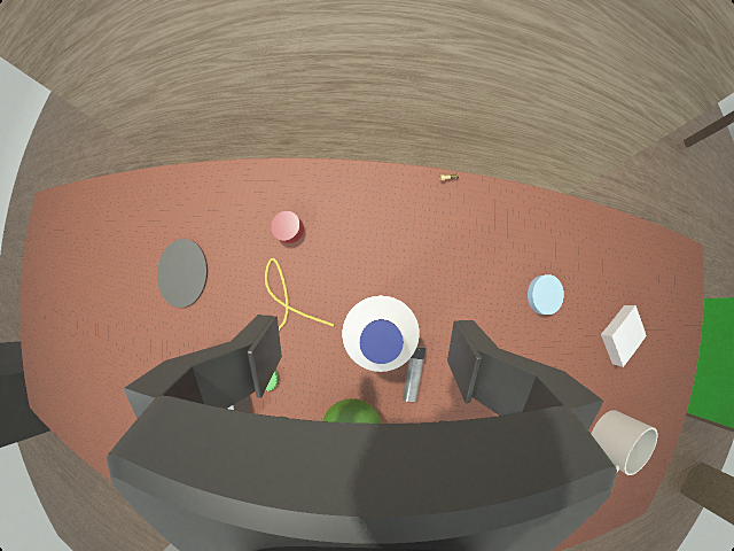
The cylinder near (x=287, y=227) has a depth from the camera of 319 millimetres.
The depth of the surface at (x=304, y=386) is 325 millimetres.
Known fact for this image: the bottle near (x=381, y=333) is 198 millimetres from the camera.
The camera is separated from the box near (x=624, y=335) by 298 millimetres.
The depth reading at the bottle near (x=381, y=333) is 198 millimetres.
